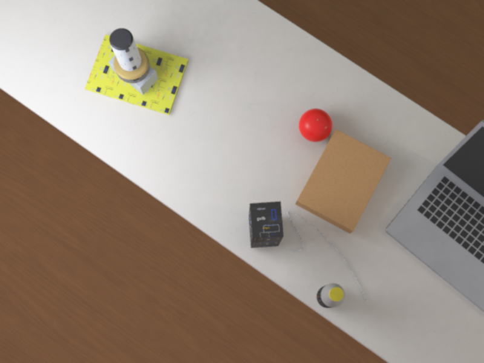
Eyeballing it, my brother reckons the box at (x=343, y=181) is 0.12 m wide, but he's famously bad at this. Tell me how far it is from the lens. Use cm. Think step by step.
Real size ~ 14.9 cm
Opposite edges: (315, 166), (371, 196)
Size in the image = sqrt((371 - 315)**2 + (196 - 166)**2) = 64 px
Focal length ~ 670 px
Depth = focal length * real size / size in the image = 670 * 14.9 / 64 = 156.0 cm
